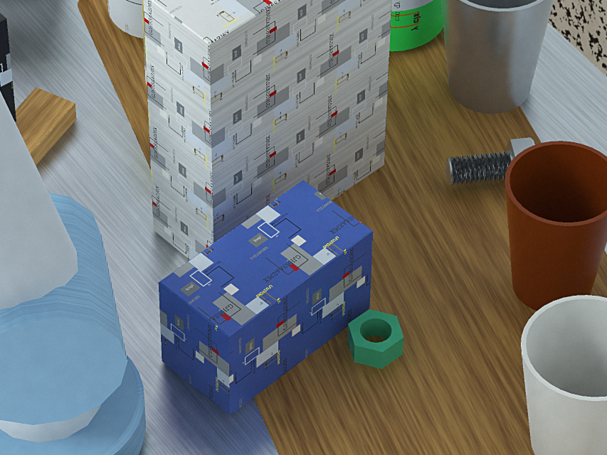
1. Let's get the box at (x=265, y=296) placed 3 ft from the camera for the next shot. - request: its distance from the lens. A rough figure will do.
5 ft
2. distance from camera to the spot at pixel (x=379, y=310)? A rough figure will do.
6 ft
